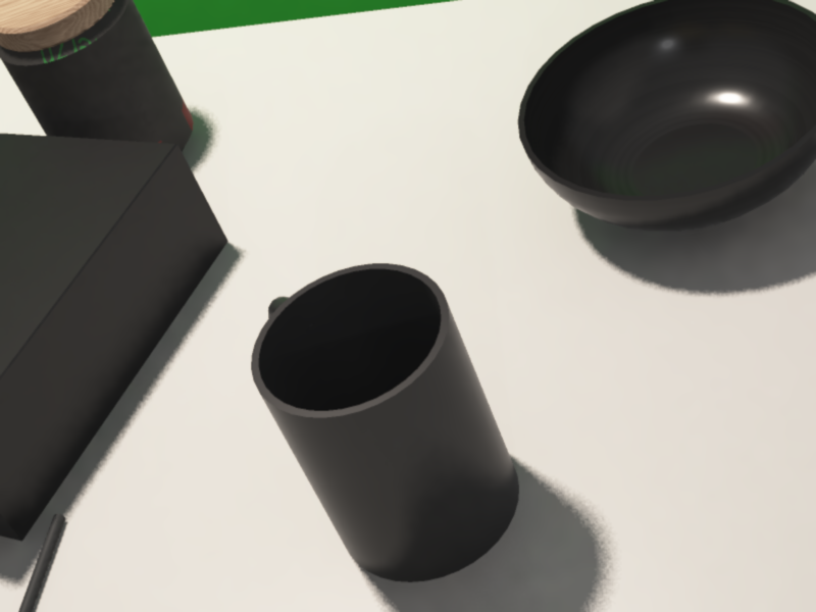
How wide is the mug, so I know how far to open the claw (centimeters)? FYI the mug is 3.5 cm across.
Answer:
3.5 centimeters
